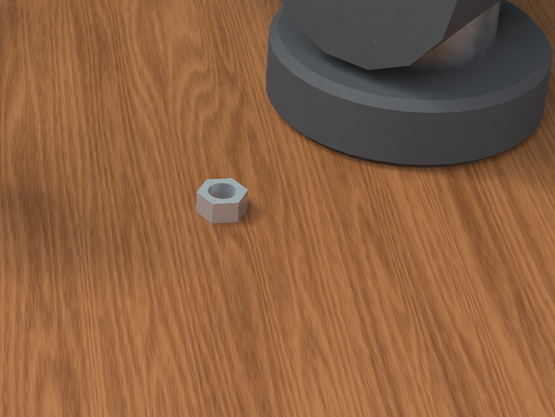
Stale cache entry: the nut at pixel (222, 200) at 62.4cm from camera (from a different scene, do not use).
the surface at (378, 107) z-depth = 77.3cm.
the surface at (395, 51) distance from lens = 76.4cm.
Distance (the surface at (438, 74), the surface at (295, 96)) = 6.5cm.
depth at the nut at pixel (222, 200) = 74.2cm.
